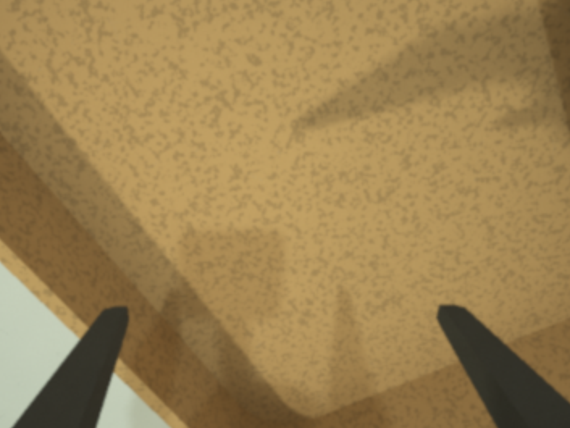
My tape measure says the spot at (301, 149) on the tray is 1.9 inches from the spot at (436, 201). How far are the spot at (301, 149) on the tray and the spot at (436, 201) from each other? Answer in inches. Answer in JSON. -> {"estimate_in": 1.9}
